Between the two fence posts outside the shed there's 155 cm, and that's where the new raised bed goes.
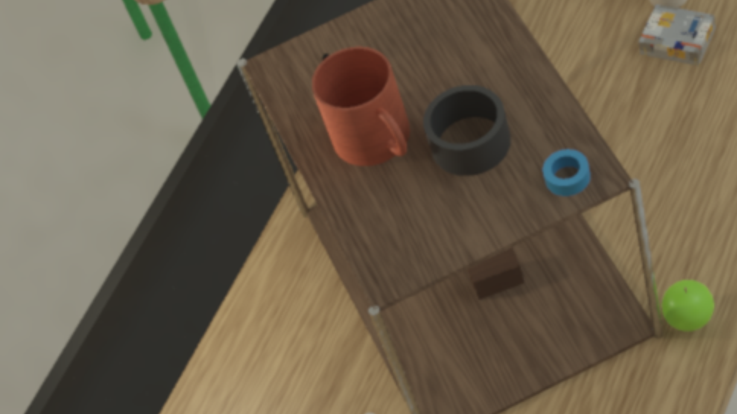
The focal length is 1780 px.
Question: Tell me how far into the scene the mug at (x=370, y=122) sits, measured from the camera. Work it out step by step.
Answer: Real size ~ 8.6 cm
Edges: (324, 119), (397, 94)
Apparent size = sqrt((397 - 324)**2 + (119 - 94)**2) = 77 px
Distance from the camera = focal length * real size / apparent size = 1780 * 8.6 / 77 = 198.8 cm
